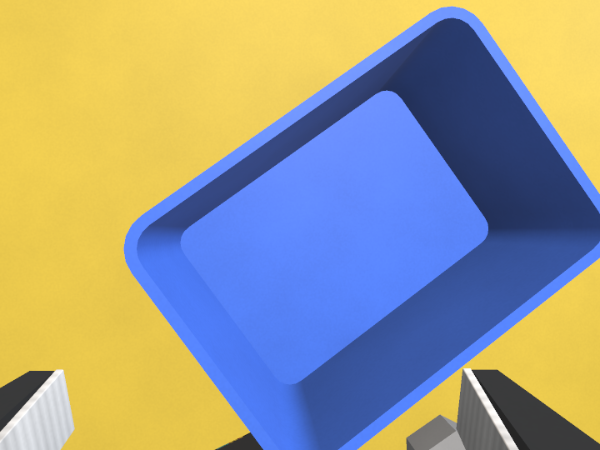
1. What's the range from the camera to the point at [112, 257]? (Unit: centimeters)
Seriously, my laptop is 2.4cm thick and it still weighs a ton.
approximately 15.1cm
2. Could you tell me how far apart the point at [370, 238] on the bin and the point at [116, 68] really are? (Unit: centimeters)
approximately 10.5cm
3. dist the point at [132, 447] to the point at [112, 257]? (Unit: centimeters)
approximately 6.5cm
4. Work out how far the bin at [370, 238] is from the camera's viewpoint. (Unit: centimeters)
approximately 15.6cm
